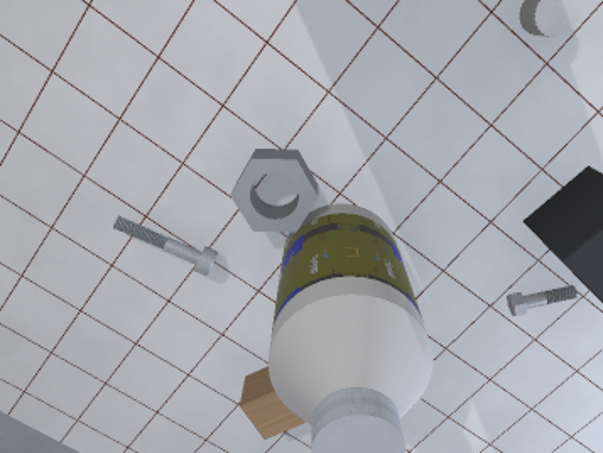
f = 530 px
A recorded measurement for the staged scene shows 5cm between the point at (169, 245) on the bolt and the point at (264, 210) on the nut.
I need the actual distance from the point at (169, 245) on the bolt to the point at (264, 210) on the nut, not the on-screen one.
It's 5cm, as stated.
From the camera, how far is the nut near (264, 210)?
Depth: 24.8cm.
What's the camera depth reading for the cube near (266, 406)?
27.3cm.
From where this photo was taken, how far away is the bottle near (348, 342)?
16.6cm.
